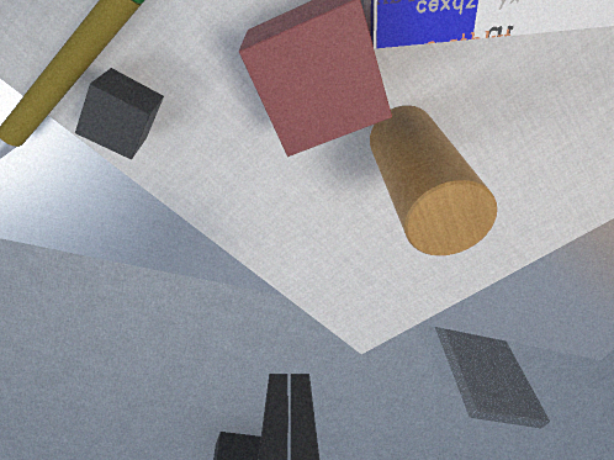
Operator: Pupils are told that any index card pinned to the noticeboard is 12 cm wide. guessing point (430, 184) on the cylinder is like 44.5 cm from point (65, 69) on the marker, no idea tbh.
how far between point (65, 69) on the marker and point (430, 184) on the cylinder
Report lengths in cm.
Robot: 16.7 cm
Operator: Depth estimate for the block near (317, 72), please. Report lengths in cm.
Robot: 15.3 cm
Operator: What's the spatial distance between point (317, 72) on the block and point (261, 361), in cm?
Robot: 183 cm
